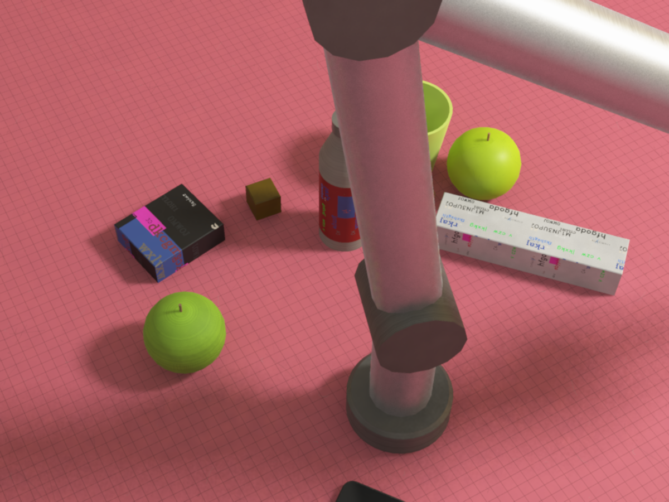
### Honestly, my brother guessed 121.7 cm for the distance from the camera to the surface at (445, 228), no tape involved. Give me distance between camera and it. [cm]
Roughly 111.5 cm.

